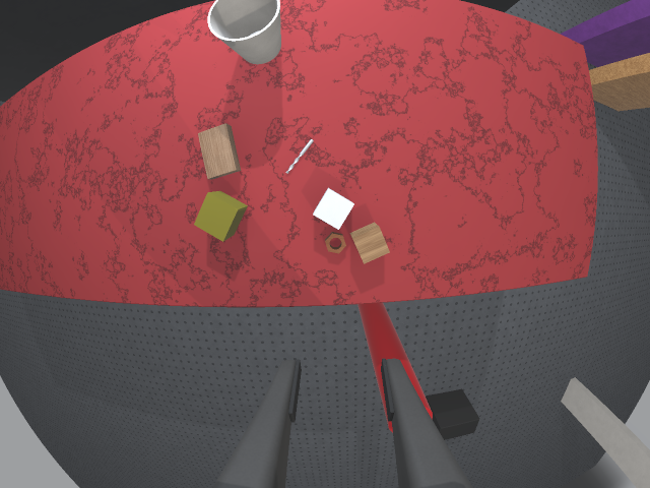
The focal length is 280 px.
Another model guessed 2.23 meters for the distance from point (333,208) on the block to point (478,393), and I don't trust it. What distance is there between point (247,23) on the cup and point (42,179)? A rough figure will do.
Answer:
About 0.51 meters
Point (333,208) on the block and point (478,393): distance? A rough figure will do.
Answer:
About 1.83 meters
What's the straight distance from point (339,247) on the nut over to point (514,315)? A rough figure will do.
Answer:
About 1.51 meters
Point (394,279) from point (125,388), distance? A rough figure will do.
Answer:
About 2.13 meters
